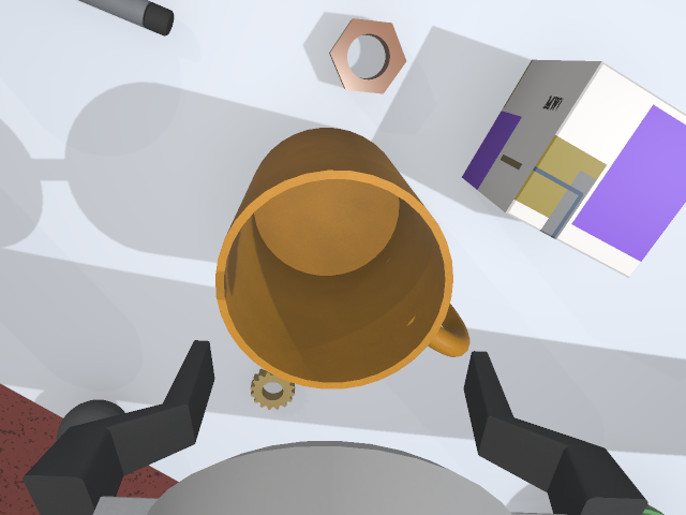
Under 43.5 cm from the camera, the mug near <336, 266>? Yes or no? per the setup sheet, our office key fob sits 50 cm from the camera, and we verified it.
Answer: yes
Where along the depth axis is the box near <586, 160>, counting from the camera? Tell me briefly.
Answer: Estimated at 22.3 cm.
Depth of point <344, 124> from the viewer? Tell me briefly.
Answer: About 28.4 cm from the camera.
